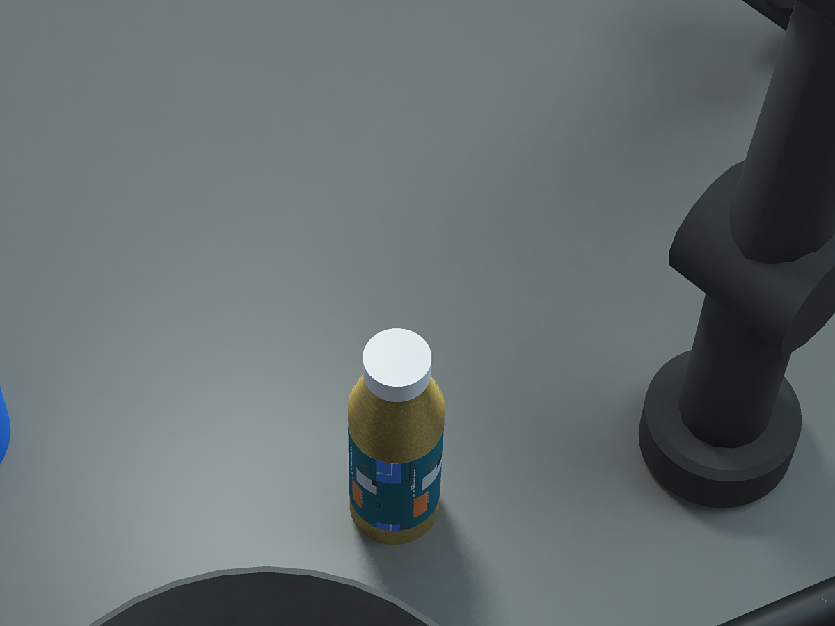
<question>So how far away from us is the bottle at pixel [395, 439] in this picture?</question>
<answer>Approximately 88.6 cm</answer>
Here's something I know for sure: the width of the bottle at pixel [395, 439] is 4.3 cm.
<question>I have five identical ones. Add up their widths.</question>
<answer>21.5 cm</answer>
